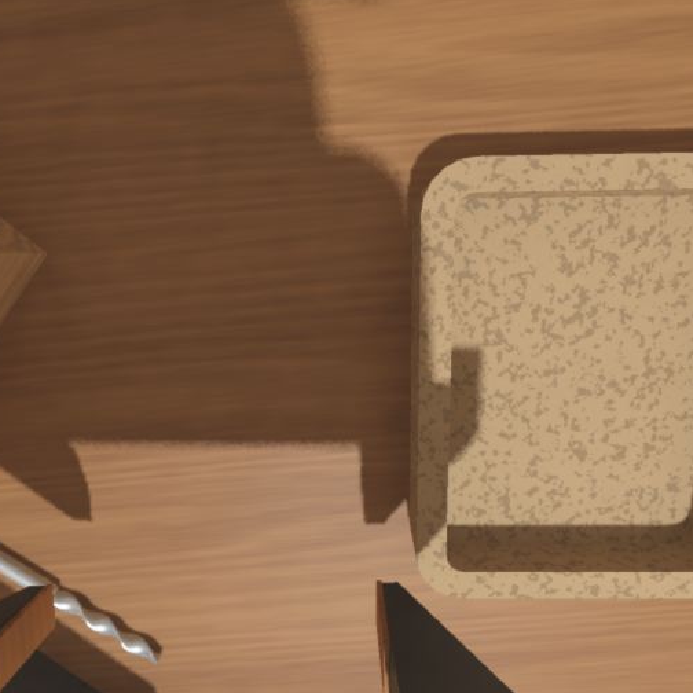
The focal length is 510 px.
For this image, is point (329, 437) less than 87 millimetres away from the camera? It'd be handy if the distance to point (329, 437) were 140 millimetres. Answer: No.
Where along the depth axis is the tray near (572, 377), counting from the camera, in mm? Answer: The distance from the camera to the tray near (572, 377) is 121 millimetres.
